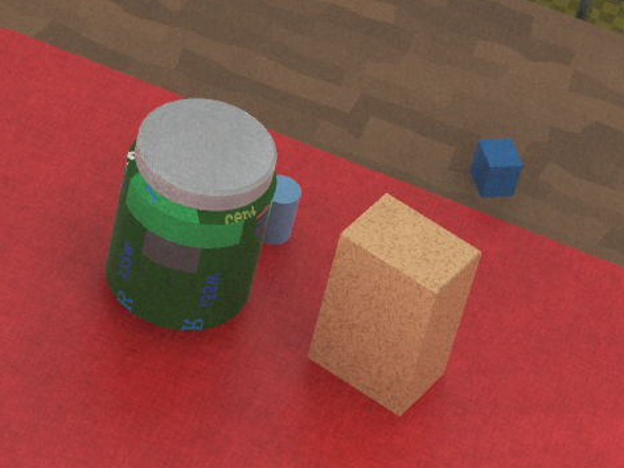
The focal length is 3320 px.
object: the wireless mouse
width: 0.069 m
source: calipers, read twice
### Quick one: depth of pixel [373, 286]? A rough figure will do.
1.7 m

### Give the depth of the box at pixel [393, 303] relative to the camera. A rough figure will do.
1.7 m

